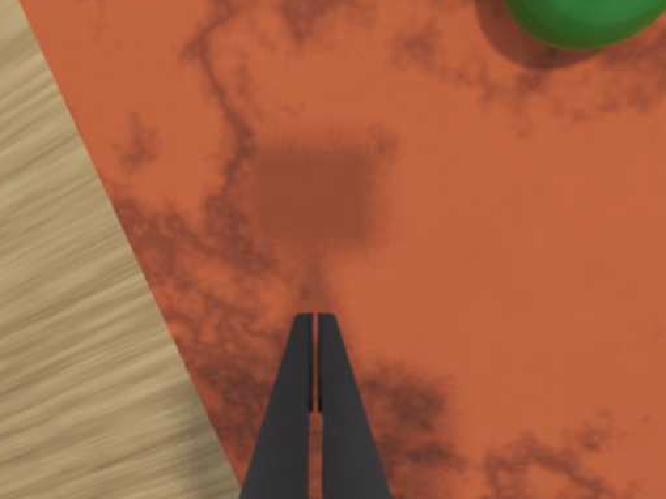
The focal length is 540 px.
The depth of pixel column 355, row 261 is 24.1 centimeters.
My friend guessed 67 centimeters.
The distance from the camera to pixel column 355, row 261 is 24.1 centimeters.
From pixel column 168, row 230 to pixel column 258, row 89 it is 7.8 centimeters.
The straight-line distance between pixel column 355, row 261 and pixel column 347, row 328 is 3.4 centimeters.
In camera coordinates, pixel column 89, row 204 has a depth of 24.8 centimeters.
